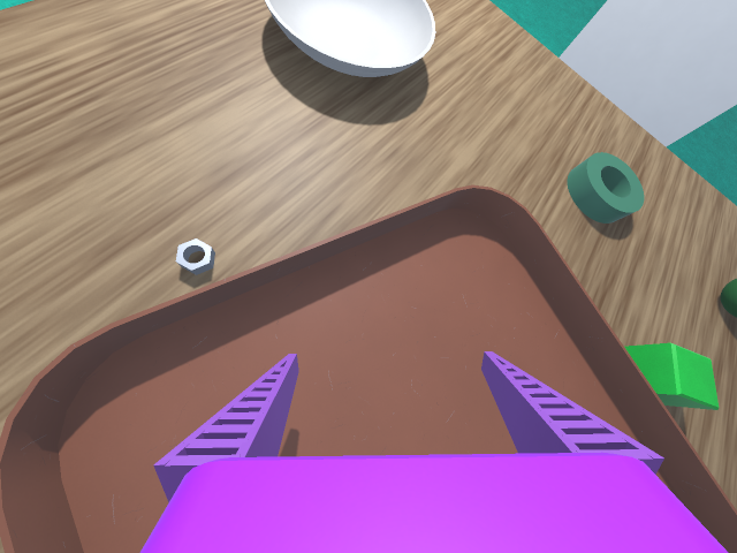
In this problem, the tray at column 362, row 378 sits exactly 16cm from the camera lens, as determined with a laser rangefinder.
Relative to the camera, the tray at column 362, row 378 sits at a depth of 16cm.
